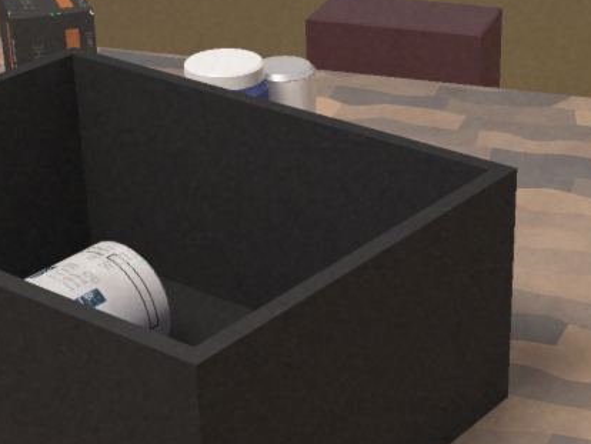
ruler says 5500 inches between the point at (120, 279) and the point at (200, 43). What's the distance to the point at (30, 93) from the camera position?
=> approximately 45.8 inches
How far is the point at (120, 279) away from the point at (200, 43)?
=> That 5500 inches doesn't fit this picture. I'd estimate 132.9 inches.
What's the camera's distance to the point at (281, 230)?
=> approximately 43.6 inches
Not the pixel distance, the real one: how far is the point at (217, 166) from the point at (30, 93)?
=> approximately 6.1 inches
